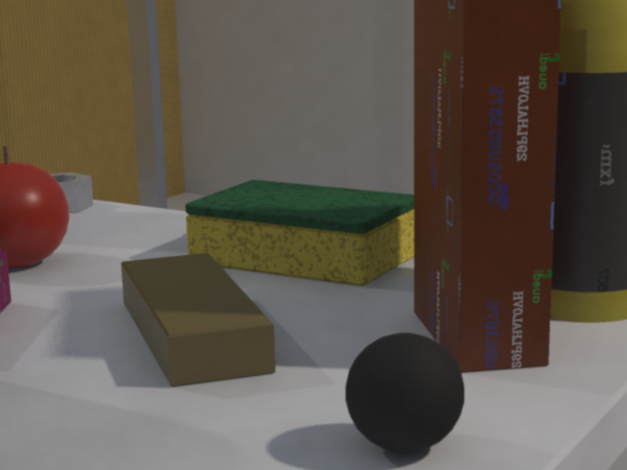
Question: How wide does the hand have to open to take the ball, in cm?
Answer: 4.1cm

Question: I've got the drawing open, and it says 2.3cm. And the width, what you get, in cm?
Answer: 2.3cm

